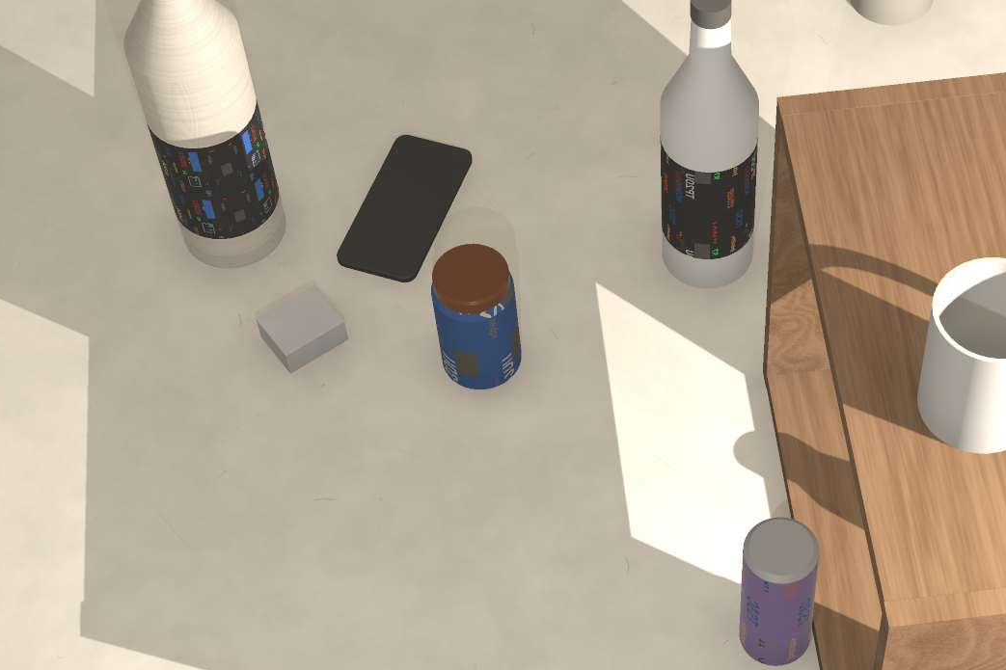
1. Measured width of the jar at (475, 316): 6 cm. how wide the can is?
5 cm
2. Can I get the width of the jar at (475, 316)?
6 cm
